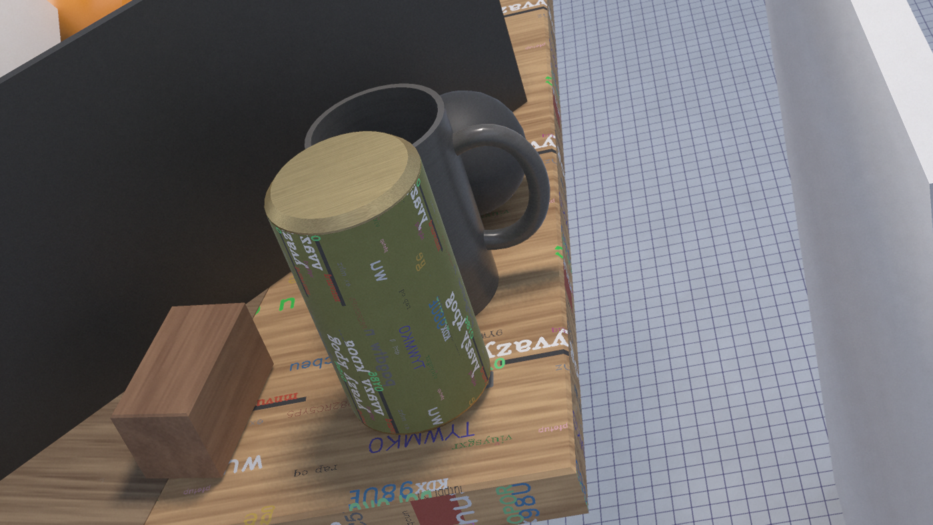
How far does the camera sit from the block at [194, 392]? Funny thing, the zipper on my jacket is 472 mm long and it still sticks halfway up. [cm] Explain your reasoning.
True size ~ 5.5 cm
Endpoints: (139, 365), (250, 415)
Size in the image = sqrt((250 - 139)**2 + (415 - 365)**2) = 122 px
Focal length ~ 1370 px
Depth = focal length * true size / size in the image = 1370 * 5.5 / 122 = 61.8 cm
